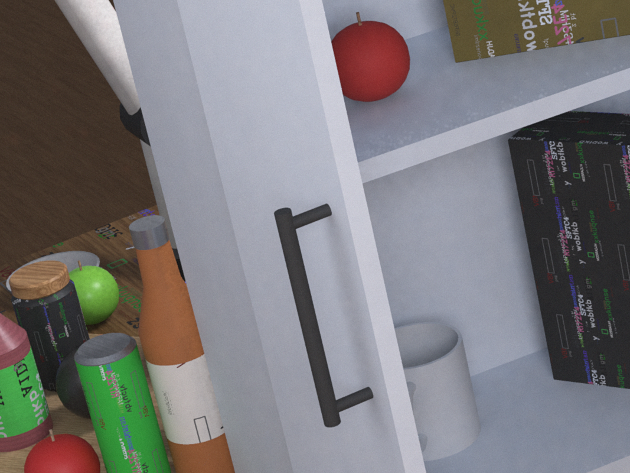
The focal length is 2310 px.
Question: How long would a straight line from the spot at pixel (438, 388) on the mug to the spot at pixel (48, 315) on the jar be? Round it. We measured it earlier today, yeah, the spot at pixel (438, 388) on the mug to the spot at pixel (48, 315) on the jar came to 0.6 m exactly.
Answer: 0.6 m

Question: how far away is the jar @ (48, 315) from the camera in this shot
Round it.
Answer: 2.9 m

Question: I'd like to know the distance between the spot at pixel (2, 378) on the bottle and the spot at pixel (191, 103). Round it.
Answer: 0.7 m

